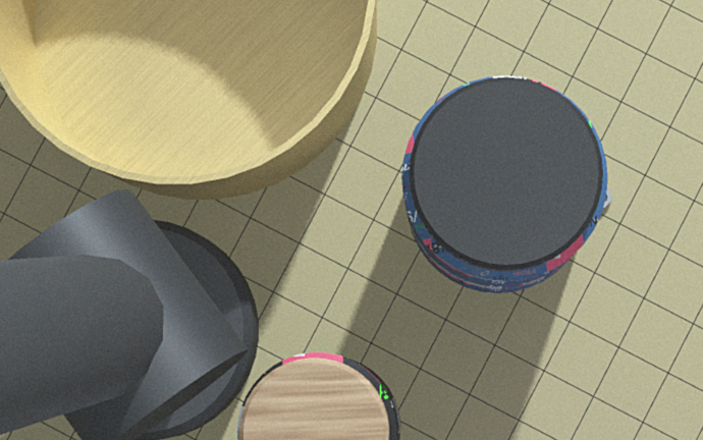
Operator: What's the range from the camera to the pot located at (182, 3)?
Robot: 0.927 m
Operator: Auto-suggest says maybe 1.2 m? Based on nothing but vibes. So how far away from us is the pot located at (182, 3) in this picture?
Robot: 0.927 m
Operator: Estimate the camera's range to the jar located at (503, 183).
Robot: 0.785 m
